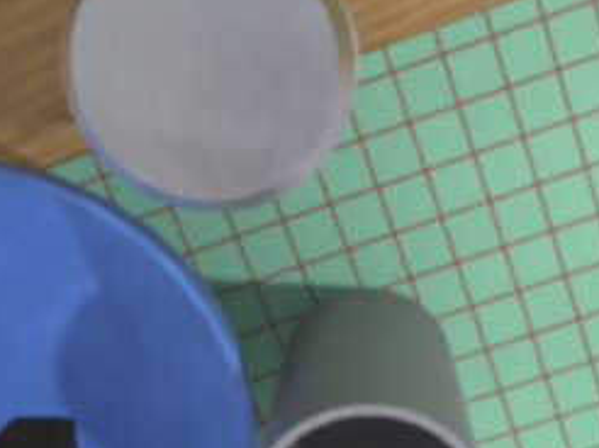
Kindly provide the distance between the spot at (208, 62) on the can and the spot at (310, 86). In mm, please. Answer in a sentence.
The 3D distance between the spot at (208, 62) on the can and the spot at (310, 86) comes to 26 millimetres.

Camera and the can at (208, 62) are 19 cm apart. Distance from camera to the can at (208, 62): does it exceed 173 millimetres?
Yes.

